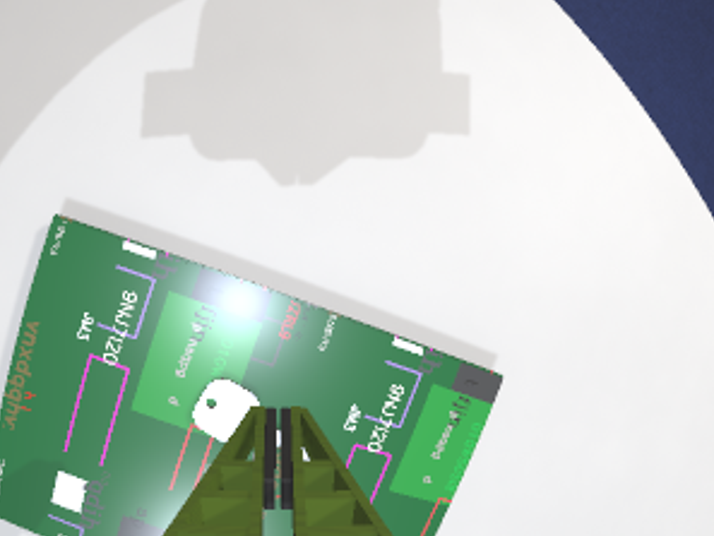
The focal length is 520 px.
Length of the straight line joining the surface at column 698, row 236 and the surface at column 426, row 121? 16.3 centimetres
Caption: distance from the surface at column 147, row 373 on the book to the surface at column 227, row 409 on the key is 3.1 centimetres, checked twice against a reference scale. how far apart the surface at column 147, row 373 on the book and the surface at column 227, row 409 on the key 3.1 centimetres
